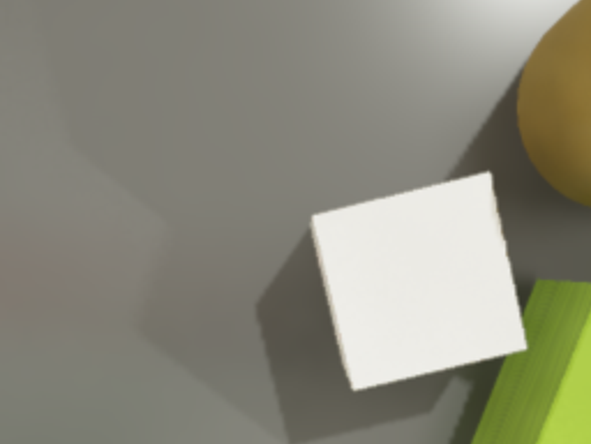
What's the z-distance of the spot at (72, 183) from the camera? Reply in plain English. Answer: Its depth is about 242 millimeters.
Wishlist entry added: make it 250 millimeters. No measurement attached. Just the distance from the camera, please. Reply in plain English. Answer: Estimated at 242 millimeters.
